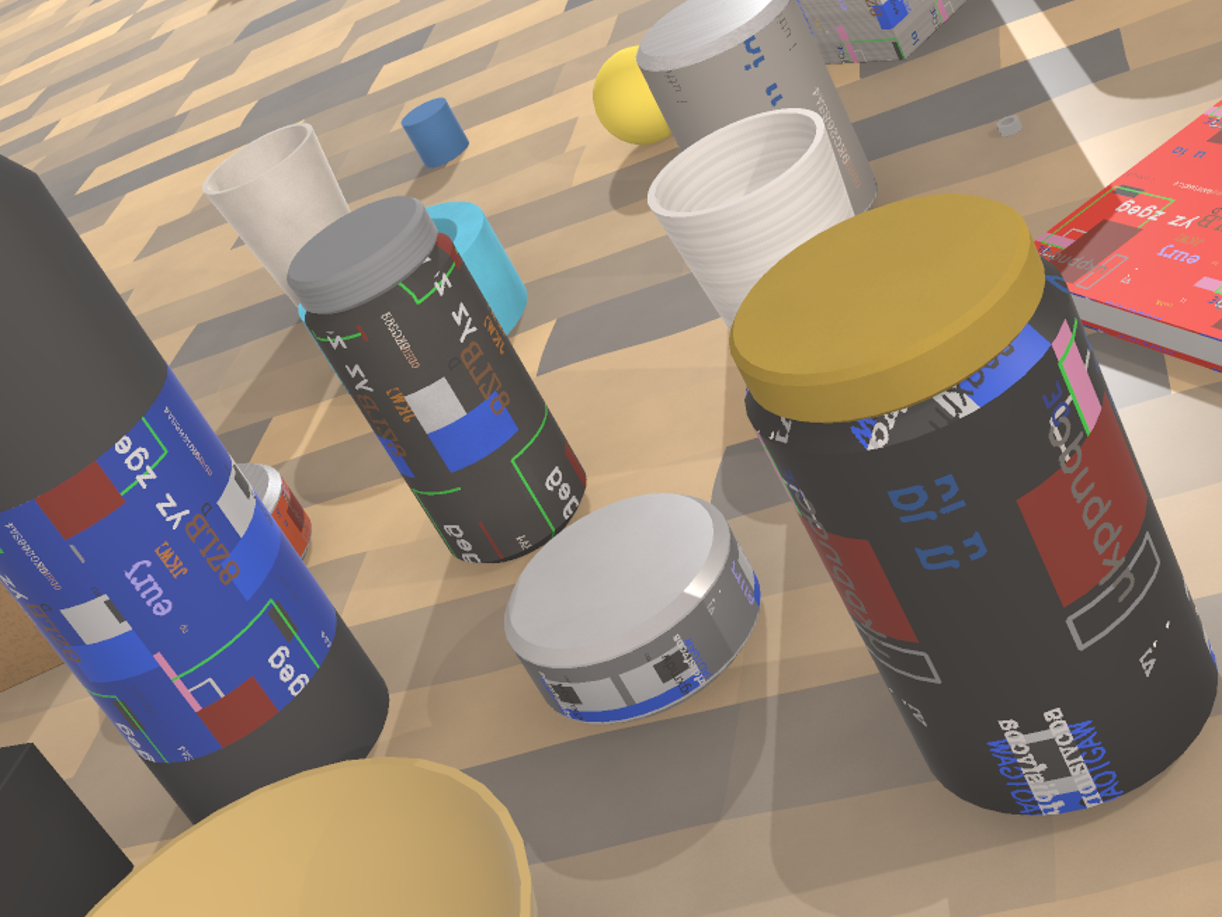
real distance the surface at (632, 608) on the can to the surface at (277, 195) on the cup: 18 in
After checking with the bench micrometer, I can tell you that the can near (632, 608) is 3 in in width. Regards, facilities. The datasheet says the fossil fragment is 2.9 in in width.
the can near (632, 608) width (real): 3 in
